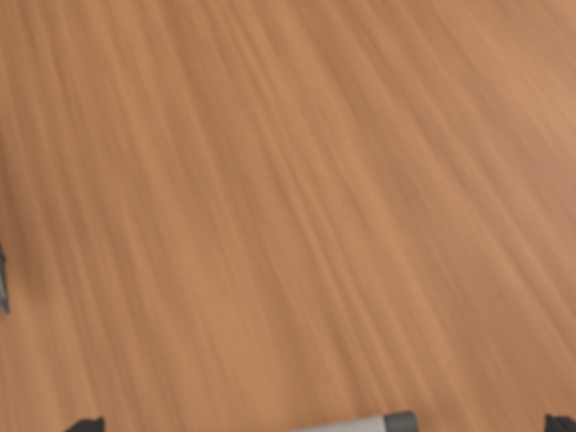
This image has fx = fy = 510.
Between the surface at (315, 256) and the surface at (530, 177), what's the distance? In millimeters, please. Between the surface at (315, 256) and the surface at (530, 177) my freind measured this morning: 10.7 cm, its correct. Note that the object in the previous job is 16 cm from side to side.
No need to estimate: it's 107 mm.
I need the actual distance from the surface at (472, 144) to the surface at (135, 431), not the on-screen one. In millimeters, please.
196 mm
